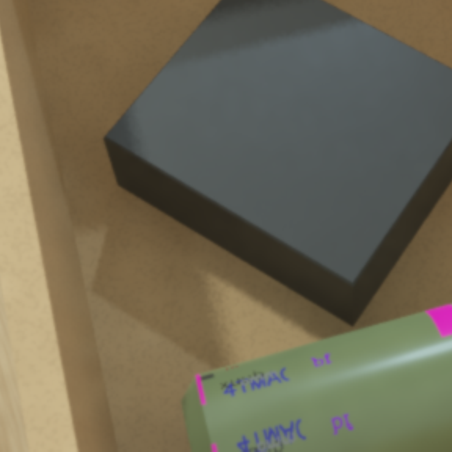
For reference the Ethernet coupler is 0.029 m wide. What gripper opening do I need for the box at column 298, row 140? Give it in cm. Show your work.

Distance ≈ 48.3 cm
Endpoints: (172, 58), (429, 212)
Span in the image = sqrt((429 - 172)^2 + (212 - 58)^2) = 300 px
Focal length ≈ 1370 px
Physical span = distance * span in the image / focal length = 48.3 * 300 / 1370 = 10.6 cm
